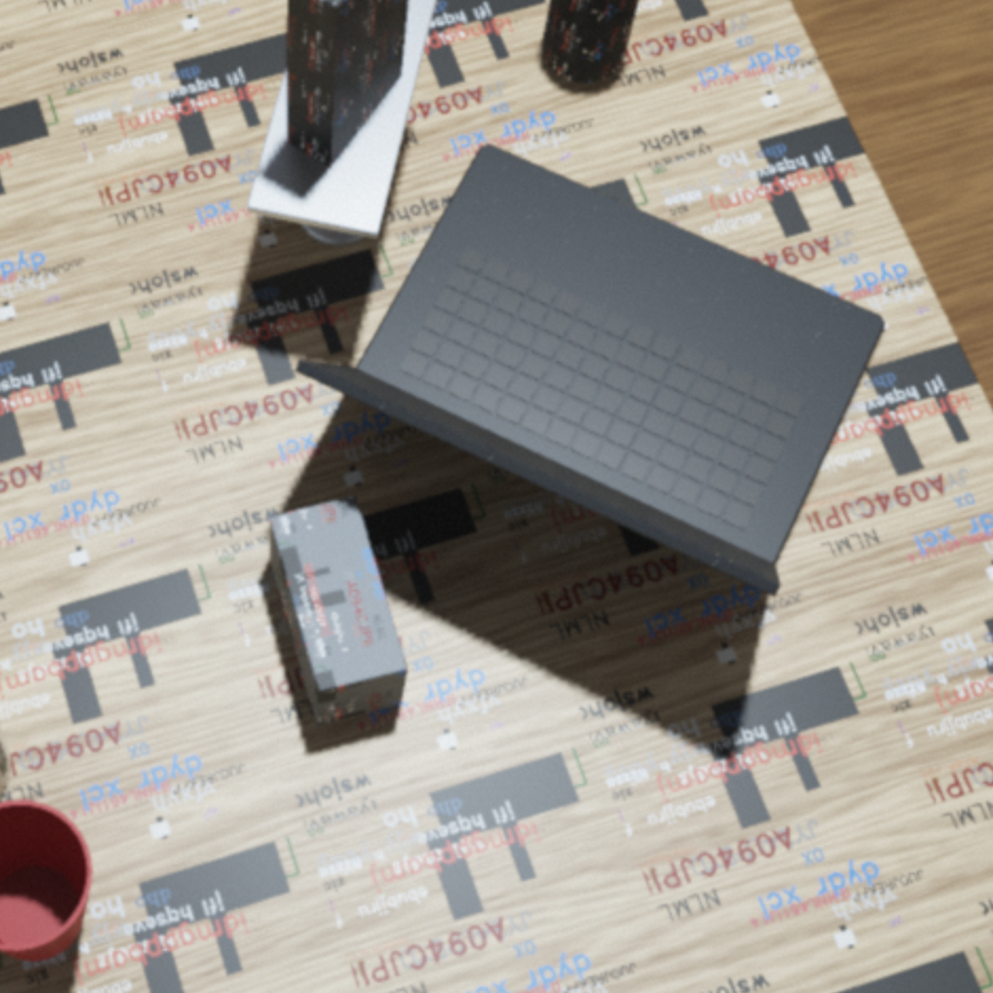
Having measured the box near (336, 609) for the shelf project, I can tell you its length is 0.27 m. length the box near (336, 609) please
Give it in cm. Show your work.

Physical size ≈ 27.0 cm (from the question)
No estimate is needed, so the answer is 27.0 cm.
